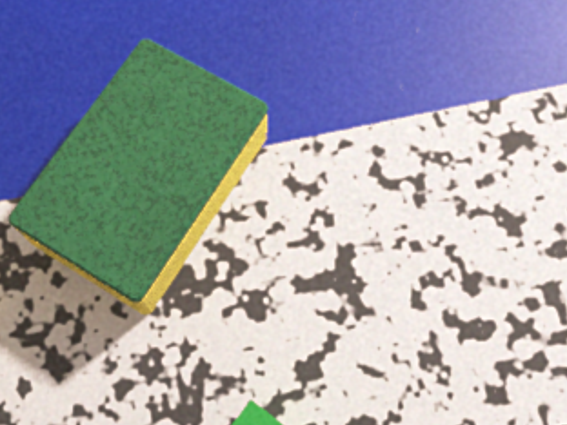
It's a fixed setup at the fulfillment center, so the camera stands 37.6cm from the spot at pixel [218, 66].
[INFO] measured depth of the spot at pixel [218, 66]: 37.6cm
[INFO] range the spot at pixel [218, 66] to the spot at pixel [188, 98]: 5.4cm
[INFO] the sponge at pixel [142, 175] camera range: 31.6cm
